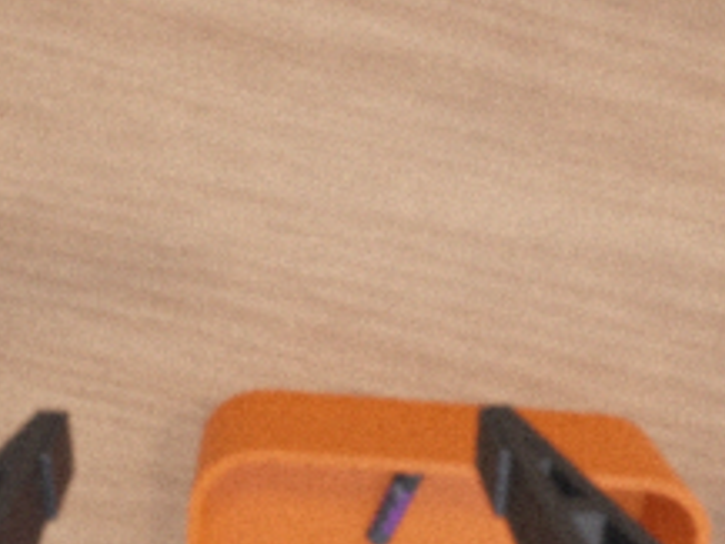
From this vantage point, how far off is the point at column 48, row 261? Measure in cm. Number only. 28.1
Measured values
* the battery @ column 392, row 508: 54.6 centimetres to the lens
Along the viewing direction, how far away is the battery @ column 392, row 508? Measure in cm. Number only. 54.6
